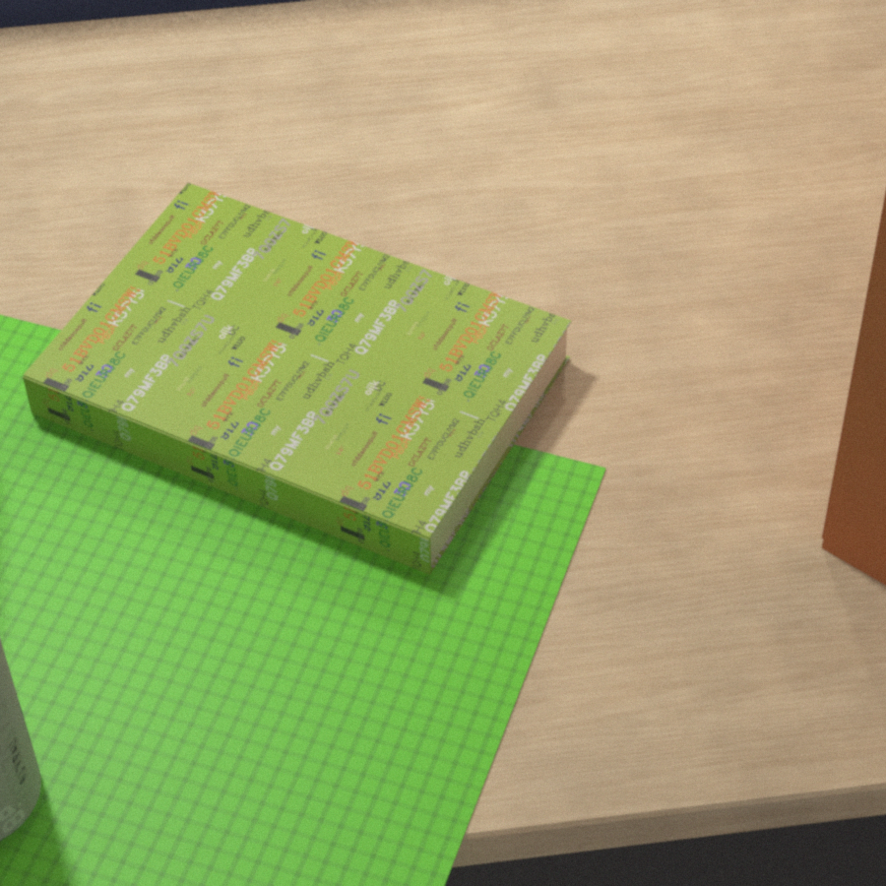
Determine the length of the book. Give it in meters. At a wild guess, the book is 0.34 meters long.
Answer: 0.251 meters
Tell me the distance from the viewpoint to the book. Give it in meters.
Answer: 1.192 meters
